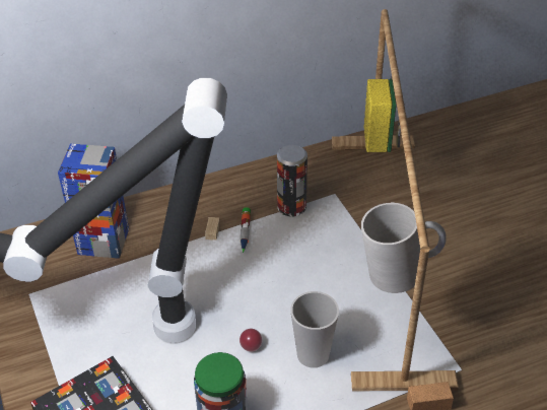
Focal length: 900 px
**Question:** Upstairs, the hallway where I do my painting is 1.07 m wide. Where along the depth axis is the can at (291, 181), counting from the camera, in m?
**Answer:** approx. 1.567 m

